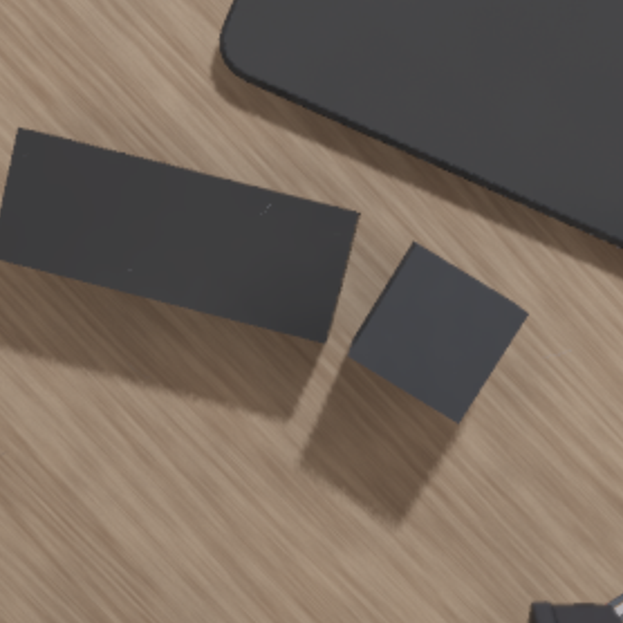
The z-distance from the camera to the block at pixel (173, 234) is 269 millimetres.
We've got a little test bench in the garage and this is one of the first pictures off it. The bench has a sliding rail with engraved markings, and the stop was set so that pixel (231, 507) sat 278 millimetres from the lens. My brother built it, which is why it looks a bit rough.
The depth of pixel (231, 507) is 278 millimetres.
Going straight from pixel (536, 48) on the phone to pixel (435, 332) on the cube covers 74 millimetres.
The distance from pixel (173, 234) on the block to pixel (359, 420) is 68 millimetres.
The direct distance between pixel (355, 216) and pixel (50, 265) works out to 73 millimetres.
